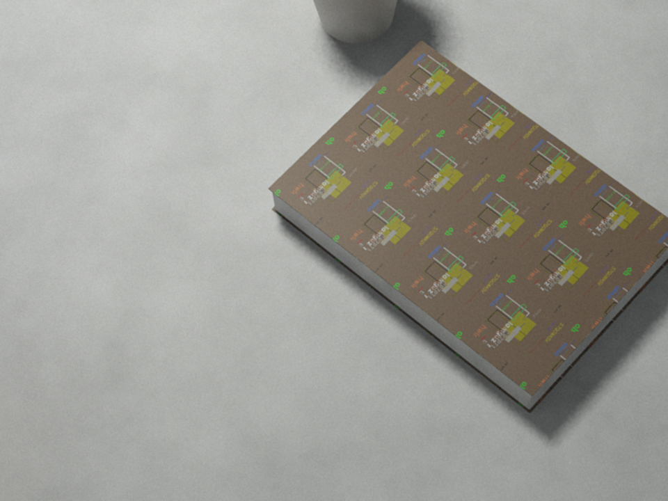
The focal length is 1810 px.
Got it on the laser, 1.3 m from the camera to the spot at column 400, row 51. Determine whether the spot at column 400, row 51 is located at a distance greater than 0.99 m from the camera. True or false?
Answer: true
